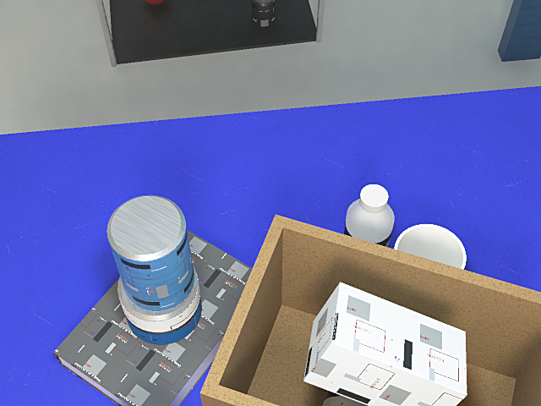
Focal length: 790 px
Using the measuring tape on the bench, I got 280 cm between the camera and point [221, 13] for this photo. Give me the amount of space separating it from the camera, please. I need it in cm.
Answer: The range from the camera to point [221, 13] is 280 cm.
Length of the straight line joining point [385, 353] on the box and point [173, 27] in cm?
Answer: The direct distance between point [385, 353] on the box and point [173, 27] works out to 216.3 cm.
